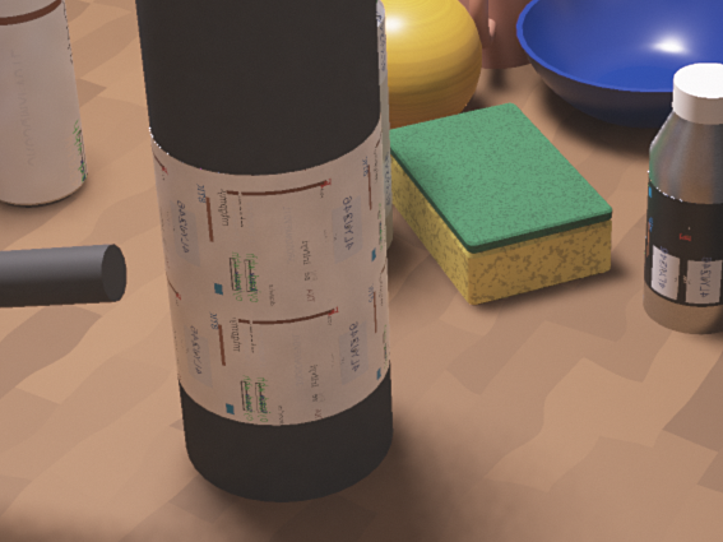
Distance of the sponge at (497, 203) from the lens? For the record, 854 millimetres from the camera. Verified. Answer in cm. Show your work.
Distance from the camera ~ 85.4 cm (from the question)
No estimate is needed, so the answer is 85.4 cm.
